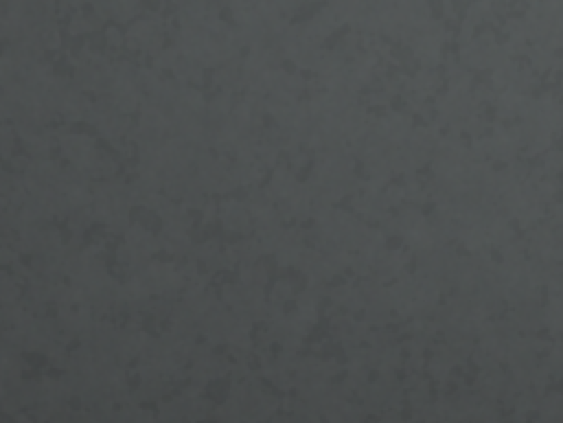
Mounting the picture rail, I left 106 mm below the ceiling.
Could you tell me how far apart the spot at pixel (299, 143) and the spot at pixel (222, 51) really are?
14 mm
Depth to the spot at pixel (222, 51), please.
82 mm
